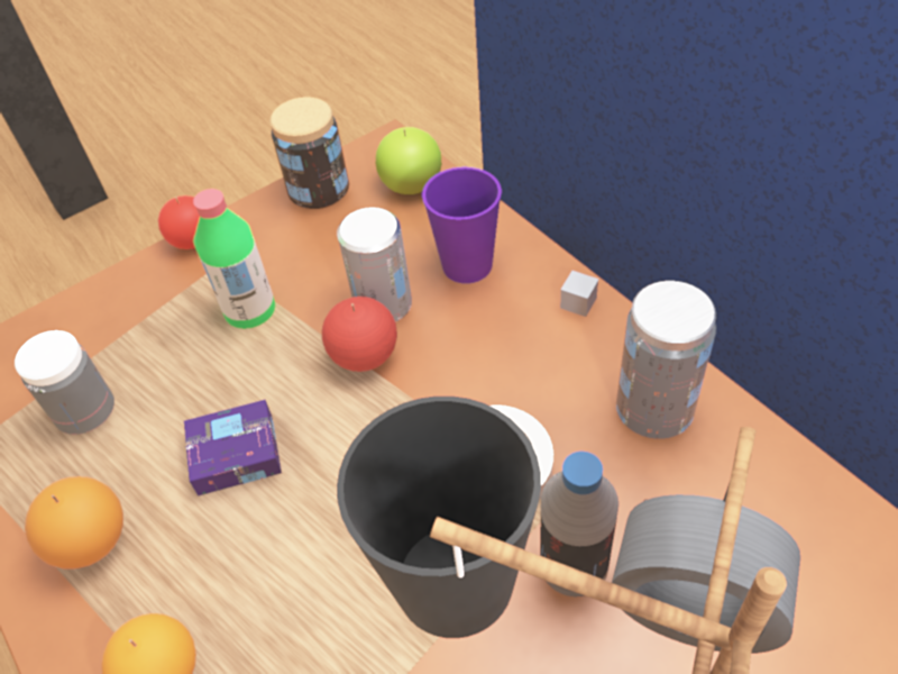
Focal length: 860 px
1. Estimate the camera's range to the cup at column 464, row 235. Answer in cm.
~92.2 centimetres
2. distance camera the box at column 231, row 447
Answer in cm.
~83.7 centimetres
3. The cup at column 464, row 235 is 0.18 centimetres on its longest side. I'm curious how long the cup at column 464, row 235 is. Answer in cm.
Roughly 12.8 centimetres. The 0.18 centimetres figure must have the wrong number or unit.
